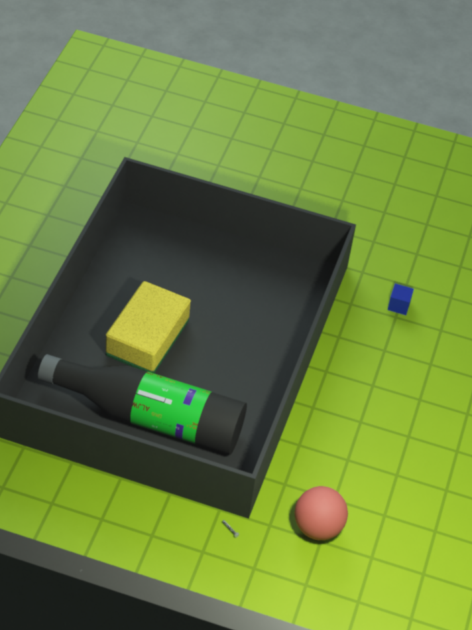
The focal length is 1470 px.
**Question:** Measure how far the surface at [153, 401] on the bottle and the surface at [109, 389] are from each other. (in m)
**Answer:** Roughly 0.05 m.

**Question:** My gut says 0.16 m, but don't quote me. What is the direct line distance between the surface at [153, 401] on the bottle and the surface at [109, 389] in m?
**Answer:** Roughly 0.05 m.

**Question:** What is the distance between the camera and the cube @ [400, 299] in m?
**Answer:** Roughly 1.78 m.

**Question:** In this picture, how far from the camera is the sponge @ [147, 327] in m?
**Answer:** Roughly 1.69 m.

